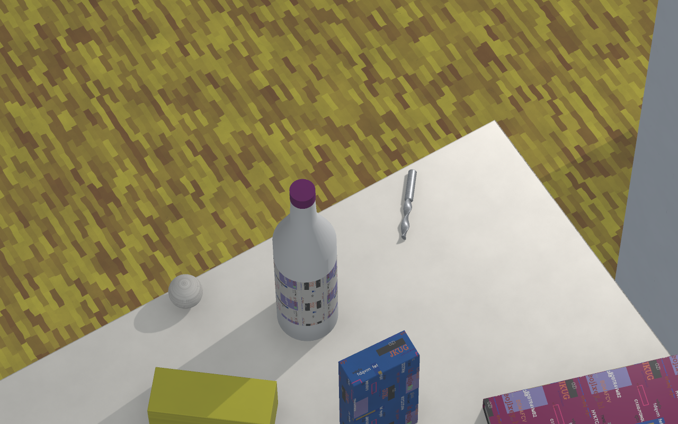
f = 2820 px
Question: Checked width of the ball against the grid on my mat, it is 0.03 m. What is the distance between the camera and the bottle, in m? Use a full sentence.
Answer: The bottle sits 2.38 m from the camera.

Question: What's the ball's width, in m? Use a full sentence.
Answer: The width across the ball works out to 0.03 m.

